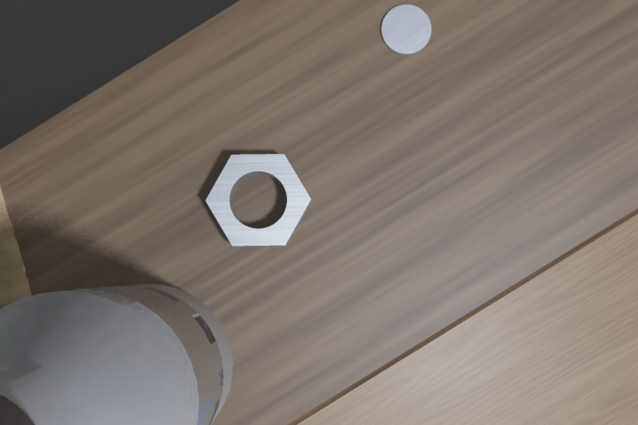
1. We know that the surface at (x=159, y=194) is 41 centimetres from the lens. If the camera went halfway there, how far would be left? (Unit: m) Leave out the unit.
0.205
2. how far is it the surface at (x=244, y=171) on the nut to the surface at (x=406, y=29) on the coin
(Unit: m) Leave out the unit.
0.08
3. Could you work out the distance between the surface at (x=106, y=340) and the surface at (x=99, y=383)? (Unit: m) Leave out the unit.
0.016
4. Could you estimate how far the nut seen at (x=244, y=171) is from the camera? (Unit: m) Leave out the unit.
0.393
